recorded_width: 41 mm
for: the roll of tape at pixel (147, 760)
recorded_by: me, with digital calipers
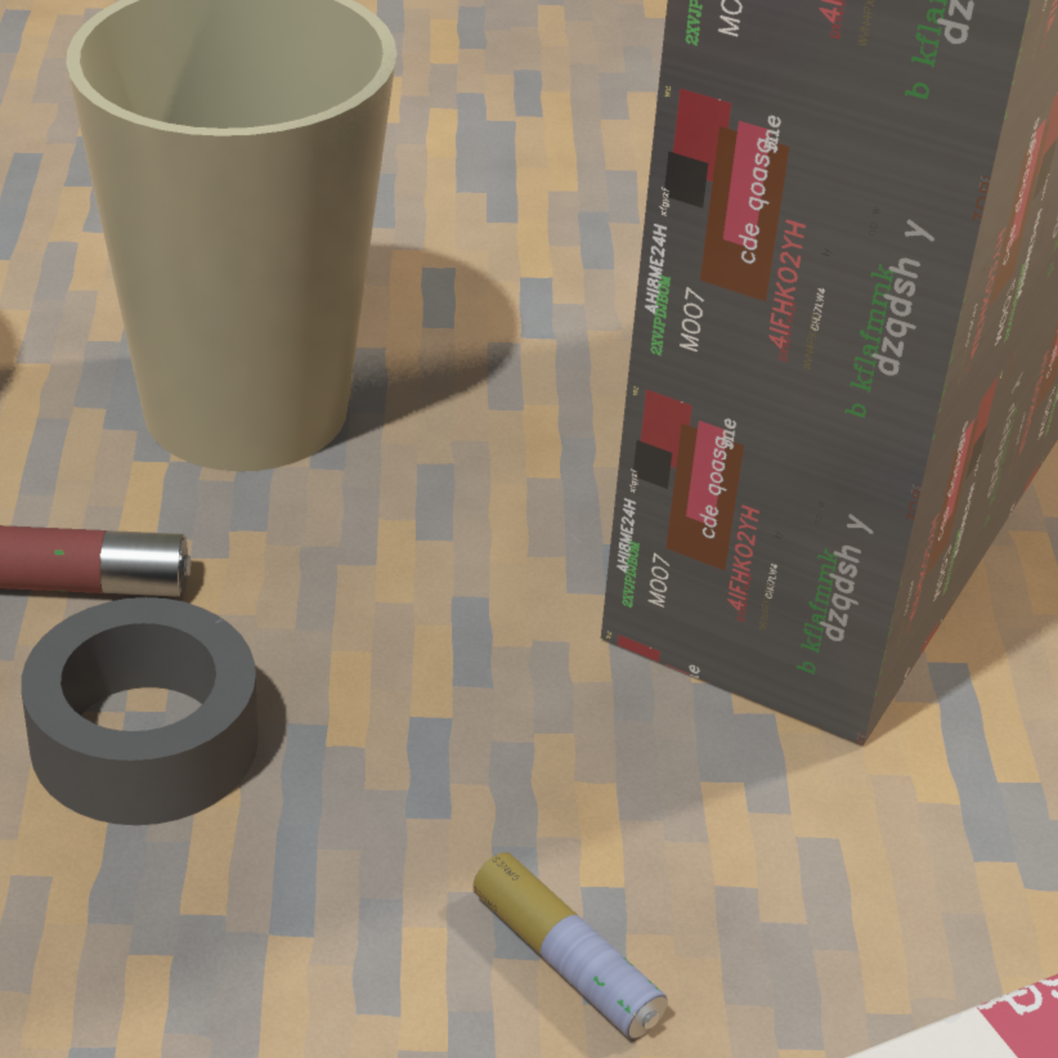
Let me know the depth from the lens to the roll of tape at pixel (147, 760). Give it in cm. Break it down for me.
Actual size ~ 4.1 cm (your figure)
Opposite edges: (24, 716), (256, 706)
Size in pixels = sqrt((256 - 24)**2 + (716 - 706)**2) = 232 px
Focal length ~ 2170 px
Distance = focal length * actual size / size in pixels = 2170 * 4.1 / 232 = 38.3 cm
